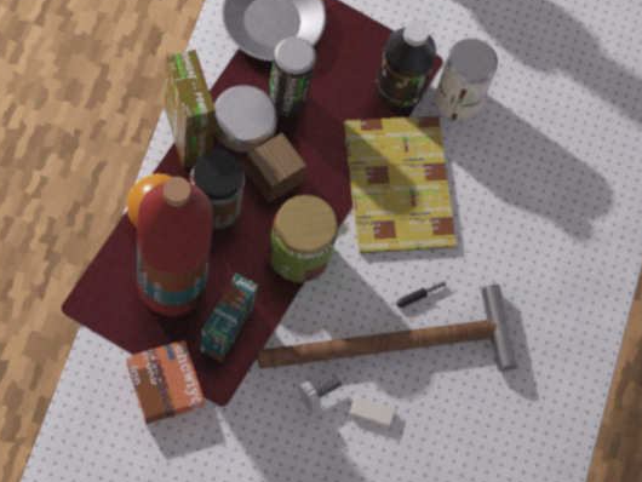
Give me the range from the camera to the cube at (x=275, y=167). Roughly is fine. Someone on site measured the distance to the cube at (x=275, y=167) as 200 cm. 200 cm
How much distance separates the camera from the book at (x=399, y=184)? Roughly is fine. Around 205 cm
